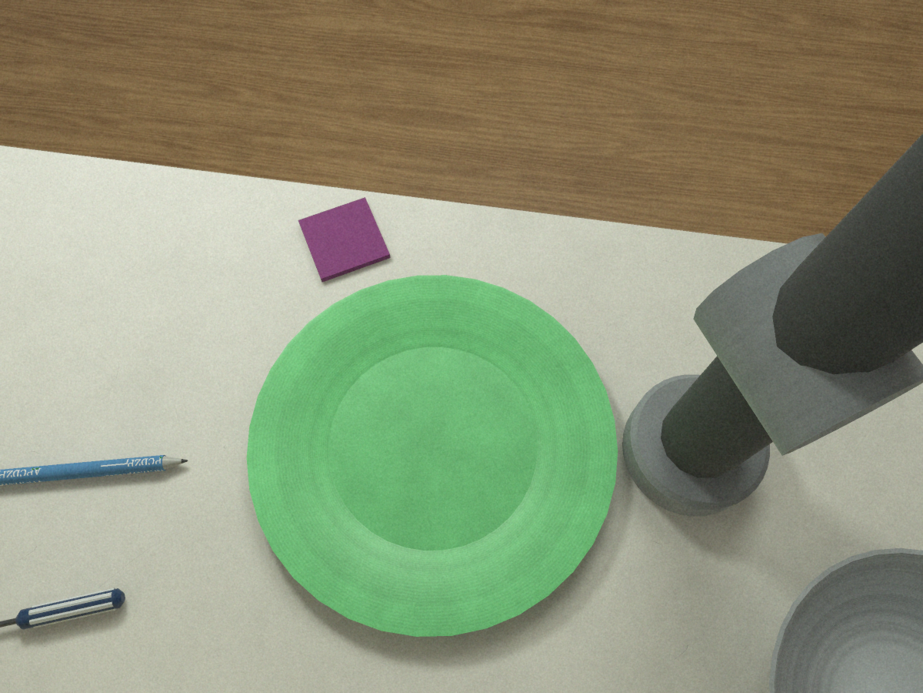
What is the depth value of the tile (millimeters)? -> 605 millimetres.
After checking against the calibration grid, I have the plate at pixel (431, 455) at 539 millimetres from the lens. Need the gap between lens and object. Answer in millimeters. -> 539 millimetres.
